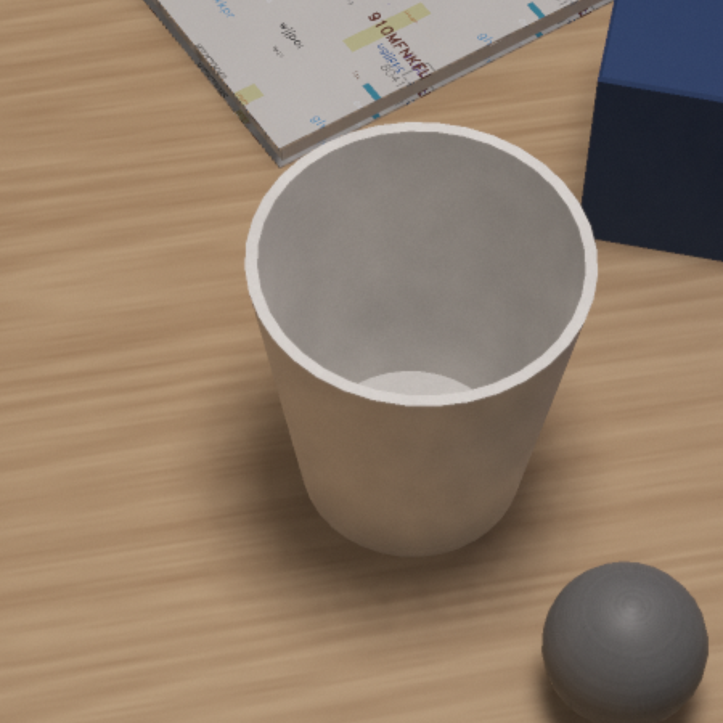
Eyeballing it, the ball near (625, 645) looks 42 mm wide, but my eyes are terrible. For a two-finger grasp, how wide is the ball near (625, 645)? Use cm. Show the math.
Depth ≈ 64.6 cm
Endpoints: (565, 586), (684, 704)
Span in pixels = sqrt((684 - 565)^2 + (704 - 586)^2) = 168 px
Focal length ≈ 2550 px
Real span = depth * span in pixels / focal length = 64.6 * 168 / 2550 = 4.3 cm
